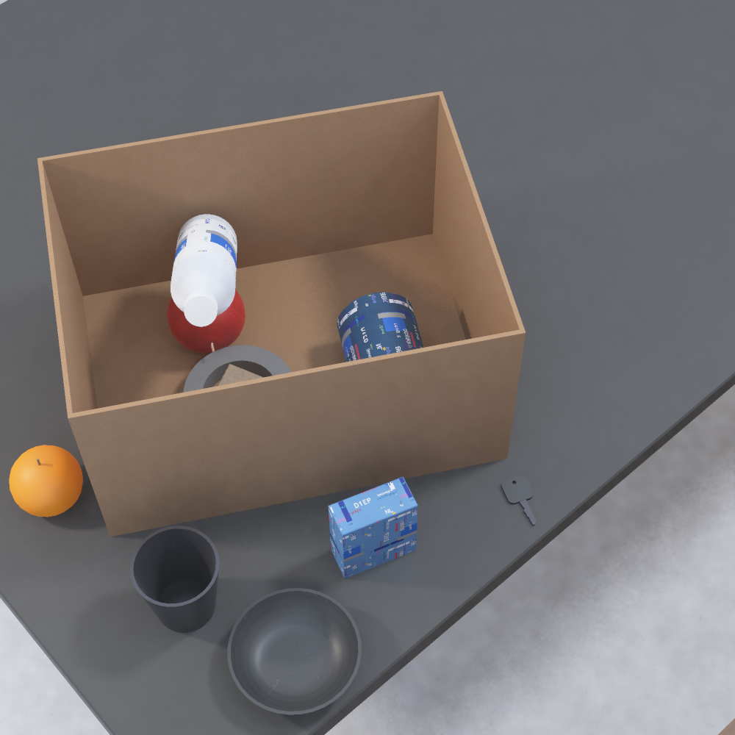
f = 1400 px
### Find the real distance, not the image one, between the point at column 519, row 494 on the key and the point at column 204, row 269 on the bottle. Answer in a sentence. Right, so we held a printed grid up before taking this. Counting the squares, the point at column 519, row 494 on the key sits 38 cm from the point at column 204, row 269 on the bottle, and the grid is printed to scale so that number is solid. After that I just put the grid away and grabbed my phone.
The stated value is 38 cm.

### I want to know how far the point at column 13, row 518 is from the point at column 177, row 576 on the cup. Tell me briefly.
Straight line: 18 cm.

